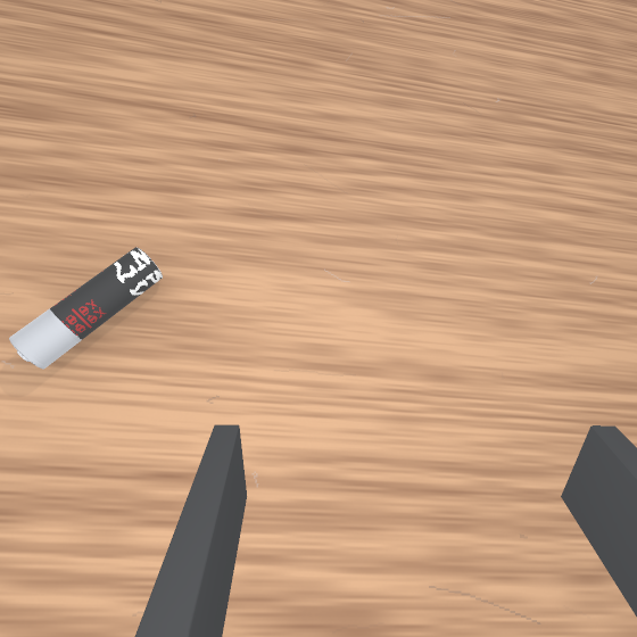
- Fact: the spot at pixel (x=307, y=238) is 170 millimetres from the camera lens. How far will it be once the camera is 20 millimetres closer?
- 150 millimetres
